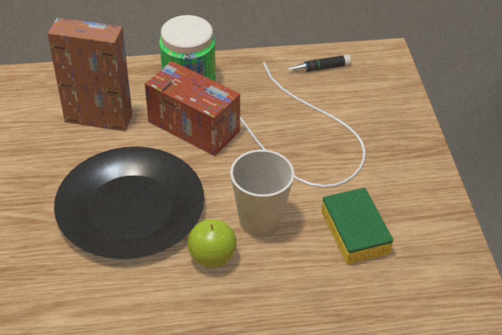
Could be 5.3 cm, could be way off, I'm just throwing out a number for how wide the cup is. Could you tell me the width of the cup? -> 7.2 cm
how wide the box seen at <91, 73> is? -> 9.9 cm
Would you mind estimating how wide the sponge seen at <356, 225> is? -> 6.7 cm
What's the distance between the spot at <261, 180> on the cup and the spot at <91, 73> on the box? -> 27.8 cm
